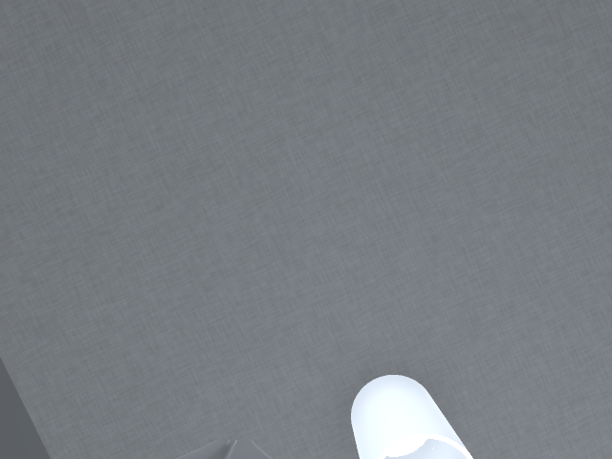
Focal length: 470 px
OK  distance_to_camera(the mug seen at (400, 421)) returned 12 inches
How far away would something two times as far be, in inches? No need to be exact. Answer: That comes to 24 inches.
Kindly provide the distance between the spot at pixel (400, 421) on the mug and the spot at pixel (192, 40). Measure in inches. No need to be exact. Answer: 13 inches
